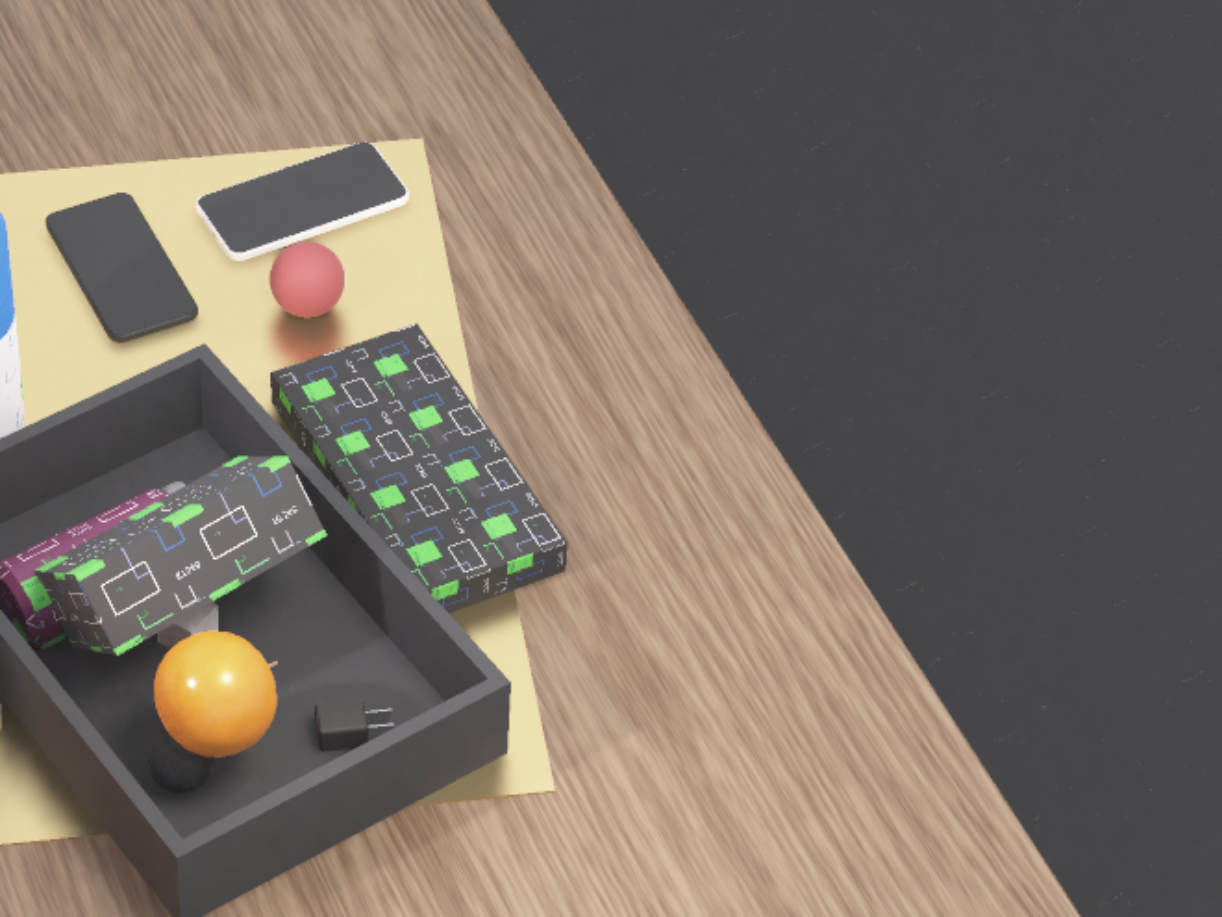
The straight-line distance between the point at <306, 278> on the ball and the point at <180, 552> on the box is 36cm.
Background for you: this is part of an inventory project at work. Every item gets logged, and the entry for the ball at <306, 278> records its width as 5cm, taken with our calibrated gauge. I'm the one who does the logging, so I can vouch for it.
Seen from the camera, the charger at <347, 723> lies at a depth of 228cm.
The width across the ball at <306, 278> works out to 5cm.
